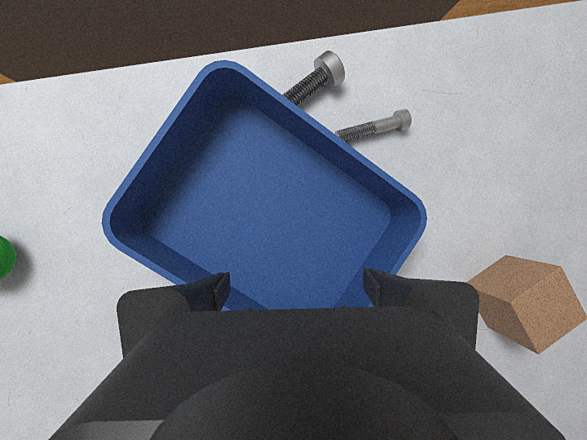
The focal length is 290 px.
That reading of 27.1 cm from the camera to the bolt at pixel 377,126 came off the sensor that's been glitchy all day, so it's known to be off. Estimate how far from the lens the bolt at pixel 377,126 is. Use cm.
33.9 cm.
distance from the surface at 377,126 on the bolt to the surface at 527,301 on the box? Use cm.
25.8 cm.
